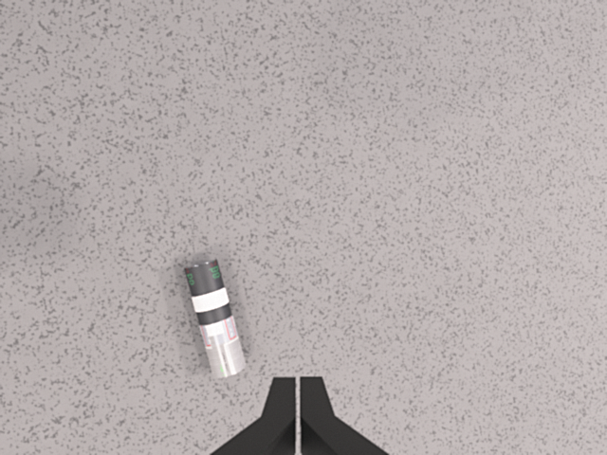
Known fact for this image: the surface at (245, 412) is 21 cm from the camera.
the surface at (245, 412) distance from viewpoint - 21 cm
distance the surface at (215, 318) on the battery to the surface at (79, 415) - 7.4 cm
